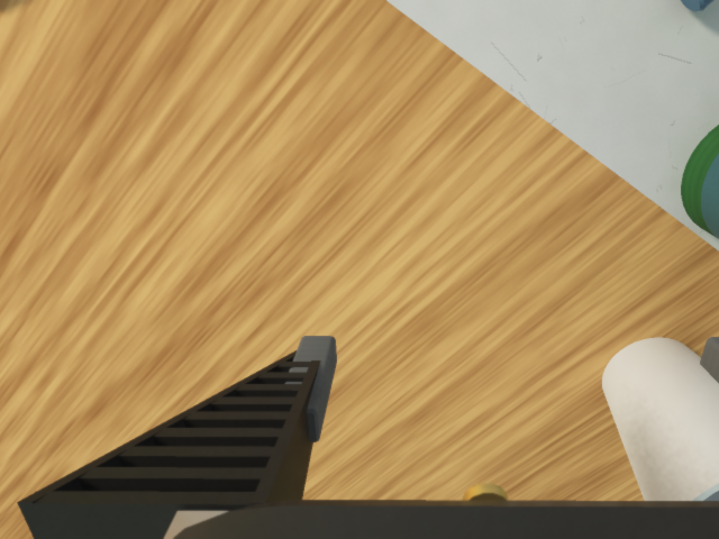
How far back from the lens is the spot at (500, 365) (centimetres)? Around 23.2 cm
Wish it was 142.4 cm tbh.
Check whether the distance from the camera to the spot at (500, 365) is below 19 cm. No
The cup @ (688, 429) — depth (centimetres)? Around 16.2 cm
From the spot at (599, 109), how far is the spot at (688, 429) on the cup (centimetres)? Around 12.5 cm
